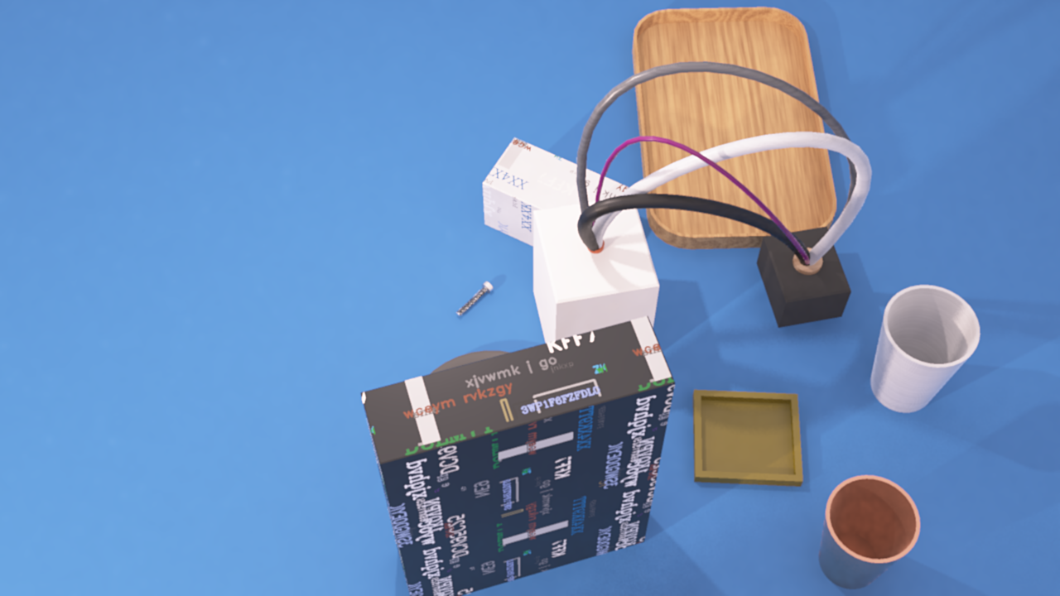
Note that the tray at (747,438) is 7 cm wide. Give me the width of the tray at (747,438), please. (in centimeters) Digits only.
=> 7
